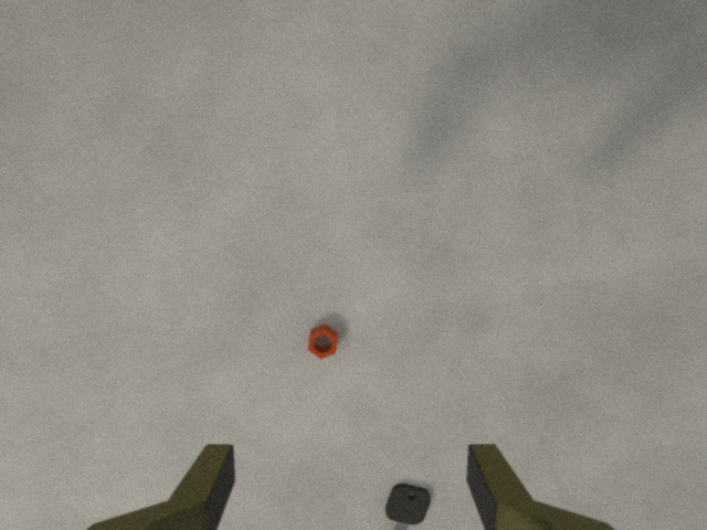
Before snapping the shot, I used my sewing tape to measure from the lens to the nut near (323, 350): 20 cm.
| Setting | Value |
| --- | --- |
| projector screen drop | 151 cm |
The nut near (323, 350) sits 20 cm from the camera.
